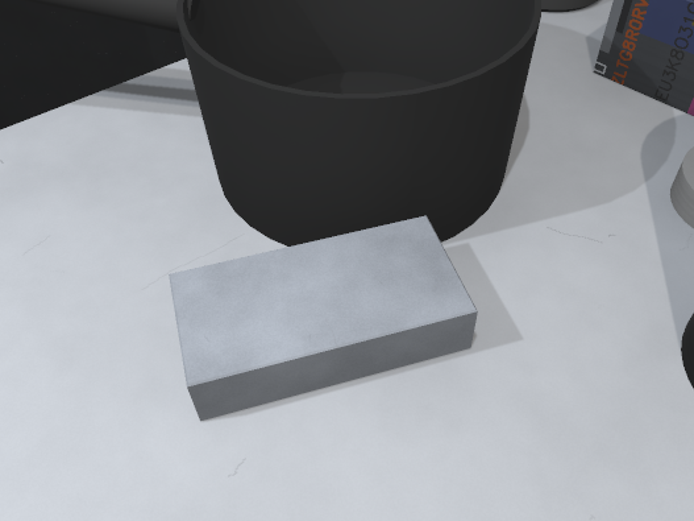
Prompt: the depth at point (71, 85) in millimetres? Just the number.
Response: 1175

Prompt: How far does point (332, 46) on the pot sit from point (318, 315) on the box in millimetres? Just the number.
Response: 217

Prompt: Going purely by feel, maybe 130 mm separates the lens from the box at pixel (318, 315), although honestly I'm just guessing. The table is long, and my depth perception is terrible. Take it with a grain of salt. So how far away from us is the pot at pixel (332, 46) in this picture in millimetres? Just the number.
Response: 428

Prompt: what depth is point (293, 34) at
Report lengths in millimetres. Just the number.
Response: 412

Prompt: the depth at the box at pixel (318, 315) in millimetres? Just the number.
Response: 277

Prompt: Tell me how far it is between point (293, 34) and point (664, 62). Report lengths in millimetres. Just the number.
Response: 224

